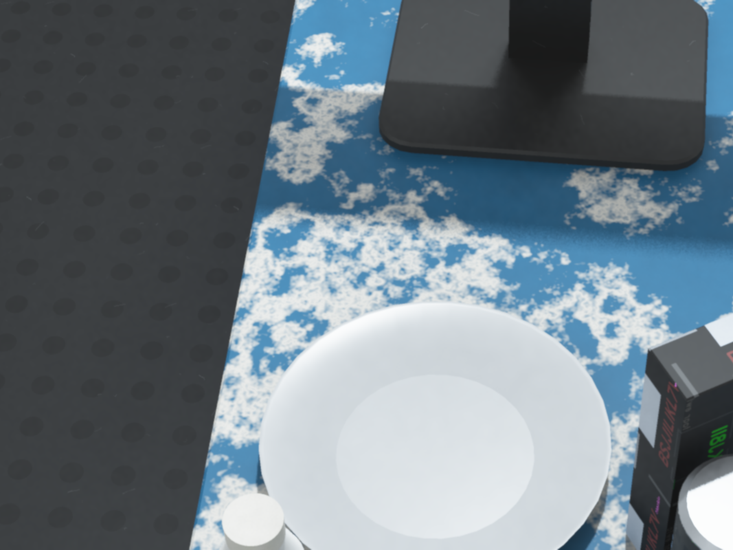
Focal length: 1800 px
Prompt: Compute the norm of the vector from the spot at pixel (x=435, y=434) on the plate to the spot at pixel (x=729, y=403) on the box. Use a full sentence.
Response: Measured in 3D, the distance from the spot at pixel (x=435, y=434) on the plate to the spot at pixel (x=729, y=403) on the box is 22.5 cm.

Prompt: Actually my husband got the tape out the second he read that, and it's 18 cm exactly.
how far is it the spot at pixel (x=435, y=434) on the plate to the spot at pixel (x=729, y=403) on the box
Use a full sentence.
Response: The straight-line distance between the spot at pixel (x=435, y=434) on the plate and the spot at pixel (x=729, y=403) on the box is 18 cm.

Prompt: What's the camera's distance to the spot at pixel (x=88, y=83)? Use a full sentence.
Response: The camera sees the spot at pixel (x=88, y=83) at a depth of 175.9 cm.

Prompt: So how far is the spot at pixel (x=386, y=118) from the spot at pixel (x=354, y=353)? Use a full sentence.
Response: From the spot at pixel (x=386, y=118) to the spot at pixel (x=354, y=353) it is 16.4 cm.

